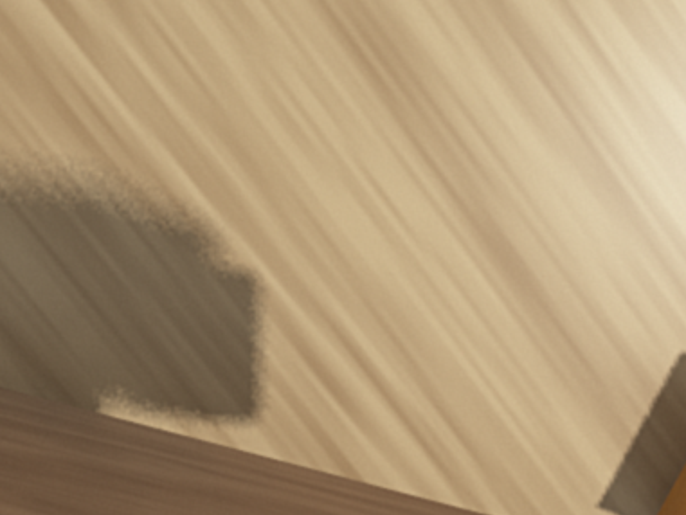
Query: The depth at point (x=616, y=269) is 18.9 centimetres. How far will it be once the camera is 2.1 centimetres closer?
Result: 16.8 centimetres
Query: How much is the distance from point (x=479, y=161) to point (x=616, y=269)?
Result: 3.2 centimetres
